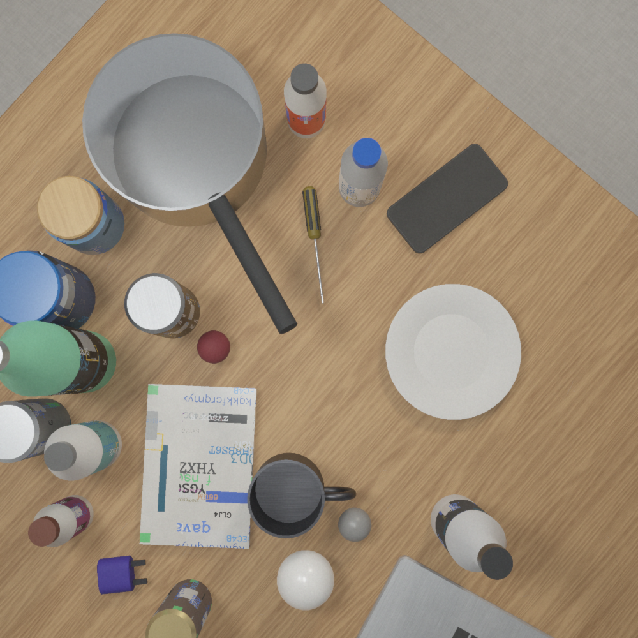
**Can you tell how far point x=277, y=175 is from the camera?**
Approximately 40 inches.

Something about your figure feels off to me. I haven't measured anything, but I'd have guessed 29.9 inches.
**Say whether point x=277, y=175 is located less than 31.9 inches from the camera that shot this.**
nope

